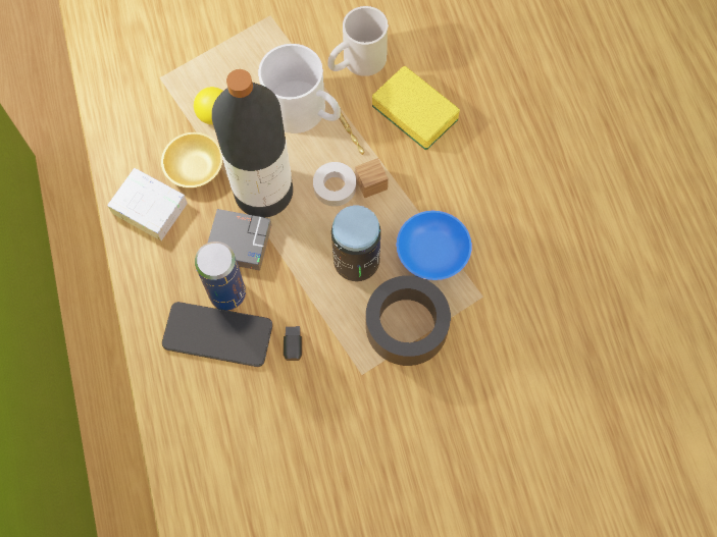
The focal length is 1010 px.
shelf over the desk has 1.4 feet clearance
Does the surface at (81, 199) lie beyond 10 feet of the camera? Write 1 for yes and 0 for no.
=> 0
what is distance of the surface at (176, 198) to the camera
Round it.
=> About 5 feet.
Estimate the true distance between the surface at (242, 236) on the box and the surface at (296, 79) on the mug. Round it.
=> Roughly 1 foot.
